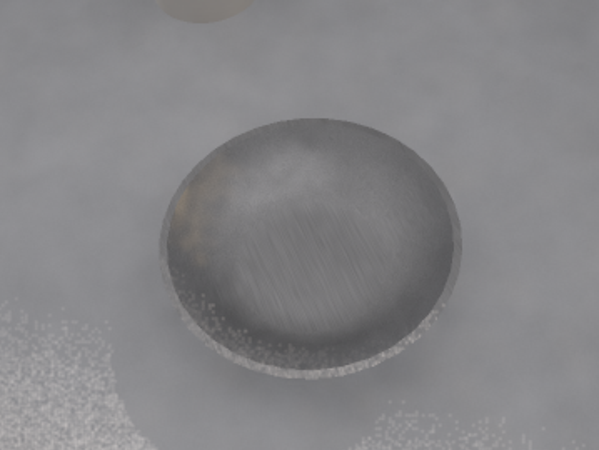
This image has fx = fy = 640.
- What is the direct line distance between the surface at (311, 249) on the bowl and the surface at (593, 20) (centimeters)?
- 18.5 centimeters
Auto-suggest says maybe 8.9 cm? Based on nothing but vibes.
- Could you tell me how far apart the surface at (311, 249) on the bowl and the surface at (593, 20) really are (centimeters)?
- 18.5 centimeters
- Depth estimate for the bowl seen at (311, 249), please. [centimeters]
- 25.7 centimeters
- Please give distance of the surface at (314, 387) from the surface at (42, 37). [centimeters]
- 23.3 centimeters
